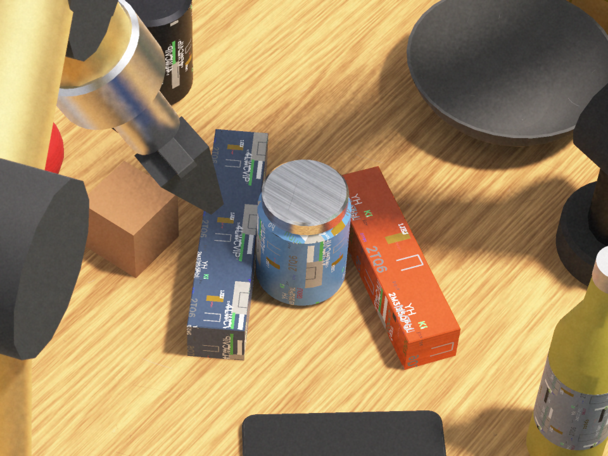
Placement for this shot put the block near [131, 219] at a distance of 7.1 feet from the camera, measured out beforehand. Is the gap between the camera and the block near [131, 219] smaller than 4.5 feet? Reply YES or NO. NO.
